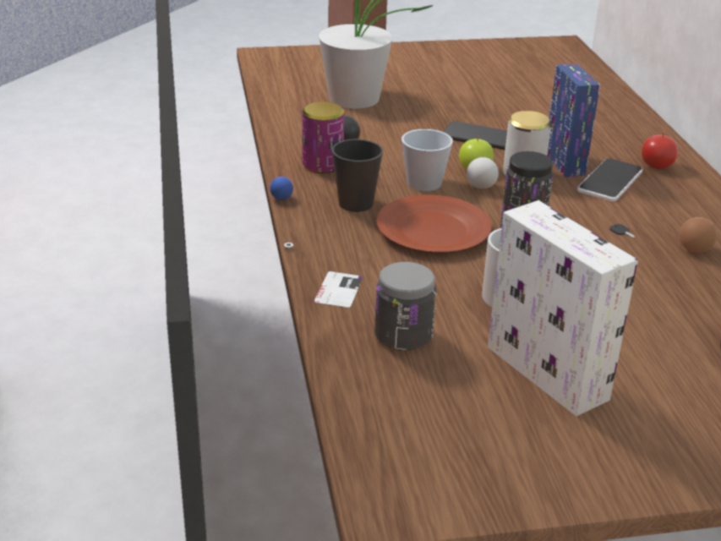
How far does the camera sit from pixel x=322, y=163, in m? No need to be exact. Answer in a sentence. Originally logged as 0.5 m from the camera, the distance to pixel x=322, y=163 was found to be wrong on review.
It's about 1.8 m away.
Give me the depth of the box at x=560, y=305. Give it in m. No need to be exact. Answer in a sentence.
It's about 1.3 m away.
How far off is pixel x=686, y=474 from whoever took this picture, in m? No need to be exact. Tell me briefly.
1.2 m, roughly.
